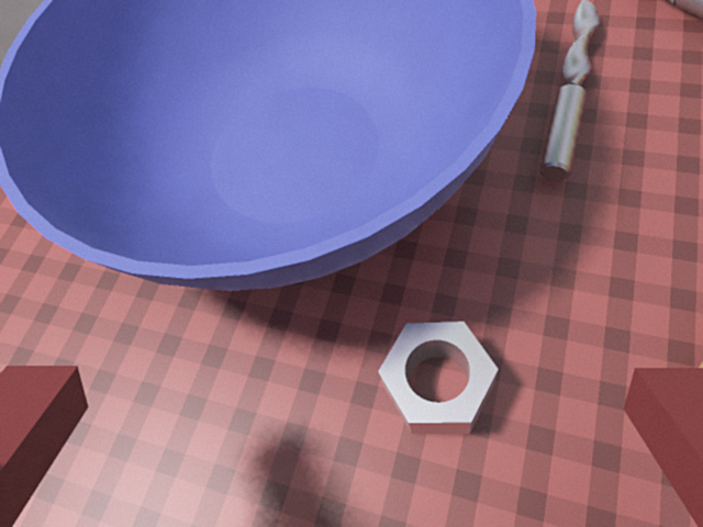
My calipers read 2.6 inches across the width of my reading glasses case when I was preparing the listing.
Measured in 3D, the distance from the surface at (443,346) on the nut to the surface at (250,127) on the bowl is 4.3 inches.
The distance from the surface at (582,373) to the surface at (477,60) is 3.7 inches.
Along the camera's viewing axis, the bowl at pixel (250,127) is 8 inches out.
